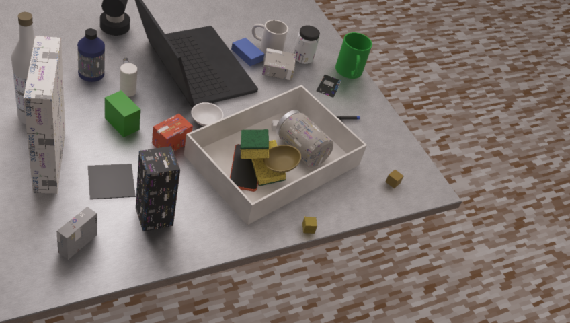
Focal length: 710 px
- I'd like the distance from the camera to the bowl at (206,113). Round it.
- about 1.9 metres
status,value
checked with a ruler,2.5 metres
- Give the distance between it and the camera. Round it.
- 2.5 metres
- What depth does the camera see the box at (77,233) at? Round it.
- about 2 metres
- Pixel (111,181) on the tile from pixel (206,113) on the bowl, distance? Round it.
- about 0.5 metres
